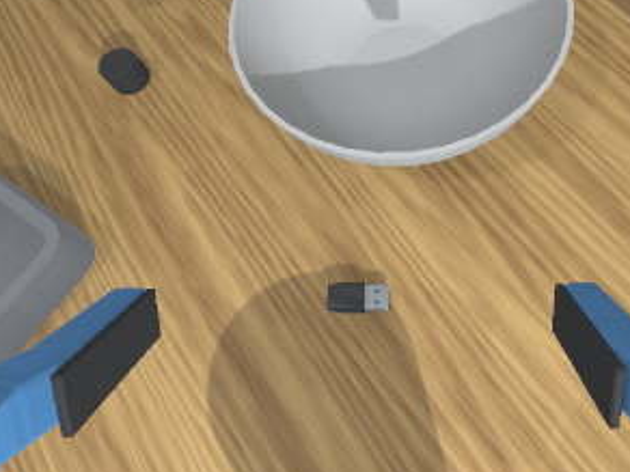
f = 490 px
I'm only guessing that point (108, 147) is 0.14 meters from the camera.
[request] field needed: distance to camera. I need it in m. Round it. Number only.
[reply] 0.32
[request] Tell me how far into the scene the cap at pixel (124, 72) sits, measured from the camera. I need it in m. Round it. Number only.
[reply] 0.31
